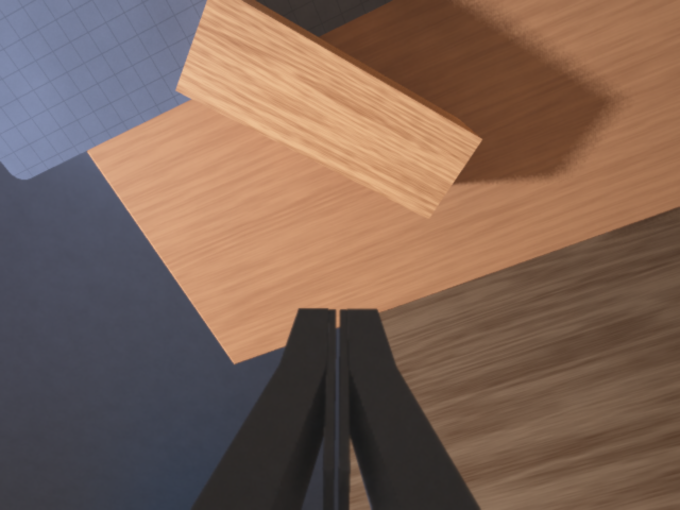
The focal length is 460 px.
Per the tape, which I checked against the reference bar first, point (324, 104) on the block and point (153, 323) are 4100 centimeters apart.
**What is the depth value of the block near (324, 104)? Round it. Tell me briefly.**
24 centimeters or so.

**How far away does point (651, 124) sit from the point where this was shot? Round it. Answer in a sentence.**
It's about 30 centimeters away.

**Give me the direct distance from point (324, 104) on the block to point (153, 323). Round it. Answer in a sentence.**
That 4100 centimeters doesn't fit this picture. I'd estimate 134 centimeters.

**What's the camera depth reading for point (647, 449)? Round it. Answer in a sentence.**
Its depth is about 47 centimeters.

